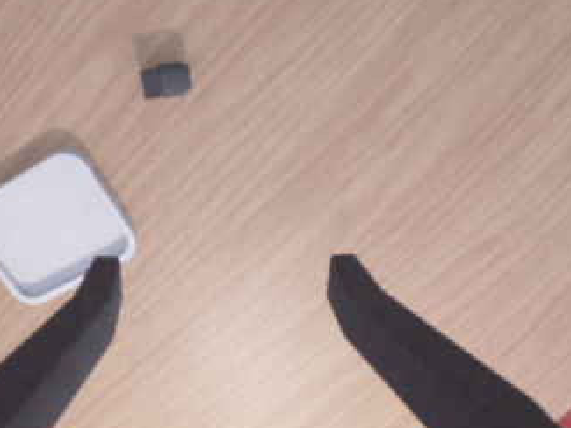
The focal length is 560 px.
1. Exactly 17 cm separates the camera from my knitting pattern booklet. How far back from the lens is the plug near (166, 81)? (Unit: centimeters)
32.7
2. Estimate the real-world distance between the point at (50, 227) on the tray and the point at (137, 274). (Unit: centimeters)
7.3
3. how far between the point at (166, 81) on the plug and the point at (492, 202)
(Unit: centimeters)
26.4
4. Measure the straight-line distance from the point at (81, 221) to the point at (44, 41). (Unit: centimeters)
12.7
